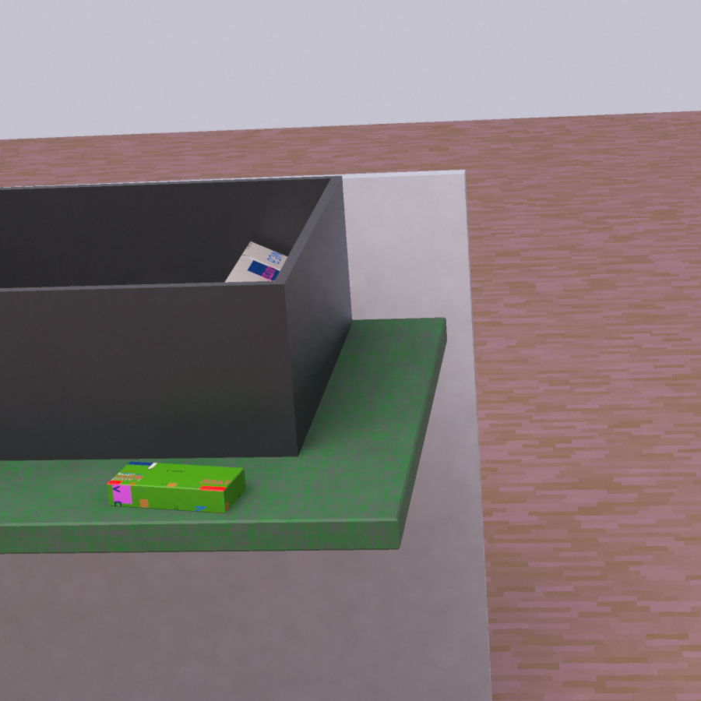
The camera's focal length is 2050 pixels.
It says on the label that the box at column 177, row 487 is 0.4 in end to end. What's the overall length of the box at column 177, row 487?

It looks closer to 0.4 ft, so I'd double-check that 0.4 in.

